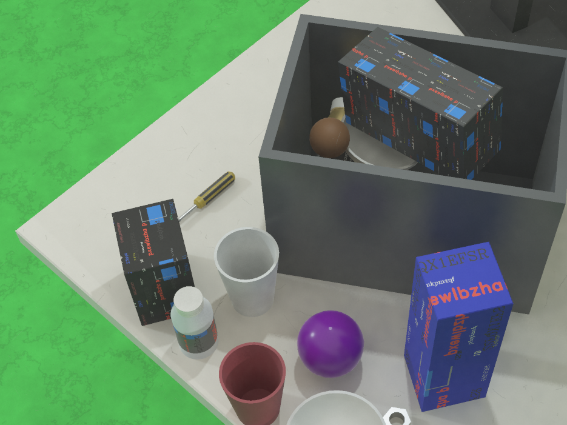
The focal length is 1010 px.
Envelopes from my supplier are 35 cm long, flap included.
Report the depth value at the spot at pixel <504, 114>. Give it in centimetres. Maybe 114 cm.
